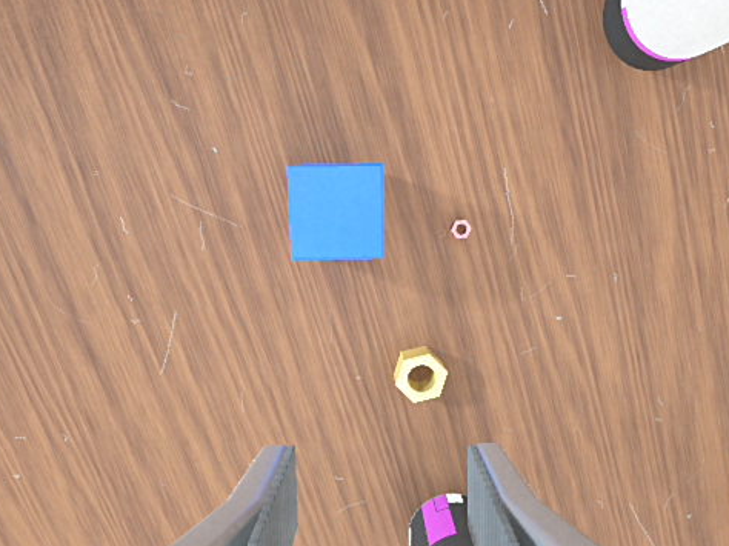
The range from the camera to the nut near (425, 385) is 8.9 inches.
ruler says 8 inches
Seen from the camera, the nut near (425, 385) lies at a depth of 8 inches.
